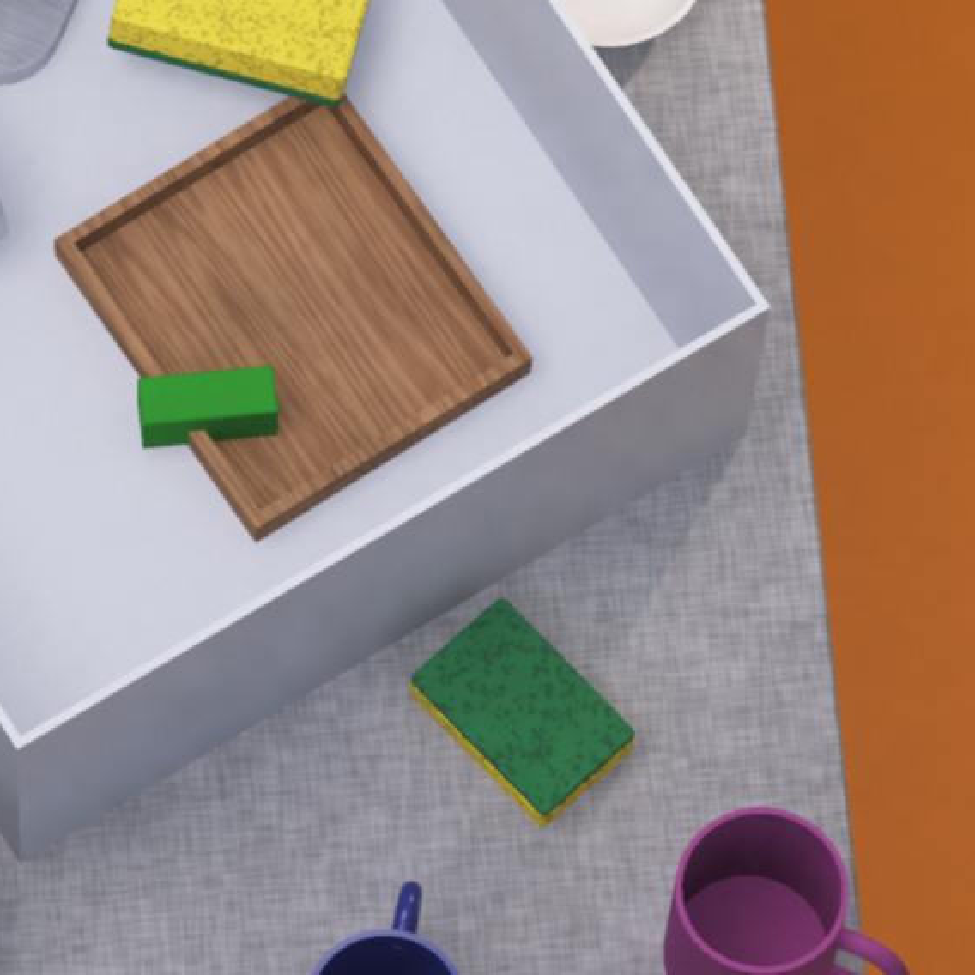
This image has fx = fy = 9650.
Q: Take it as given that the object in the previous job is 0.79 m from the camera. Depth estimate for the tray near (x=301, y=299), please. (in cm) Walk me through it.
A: Real size: about 13.2 cm
Opposite edges: (198, 371), (428, 211)
Apparent size = sqrt((428 - 198)^2 + (371 - 211)^2) = 280 px
Depth = focal length * real size / apparent size = 9650 * 13.2 / 280 = 454.9 cm
